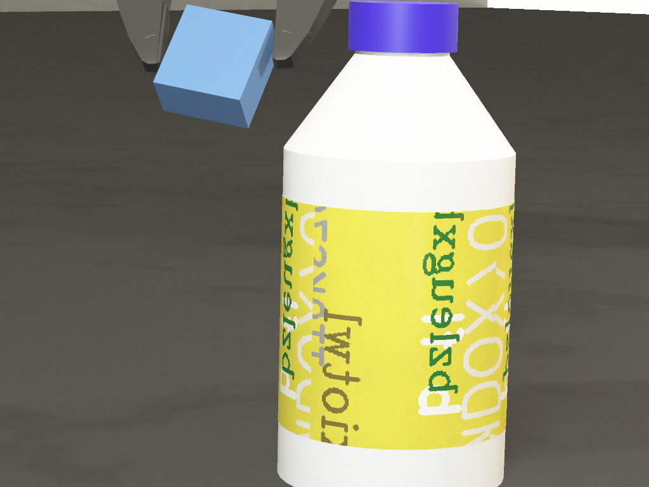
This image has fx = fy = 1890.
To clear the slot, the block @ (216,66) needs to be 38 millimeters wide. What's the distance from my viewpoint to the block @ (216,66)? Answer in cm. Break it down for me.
Real size ≈ 3.5 cm
Endpoints: (165, 54), (268, 76)
Size in pixels = √((268 − 165)² + (76 − 54)²) = 105 px
Depth = focal length × real size ÷ size in pixels = 1890 × 3.5 ÷ 105 = 63.0 cm
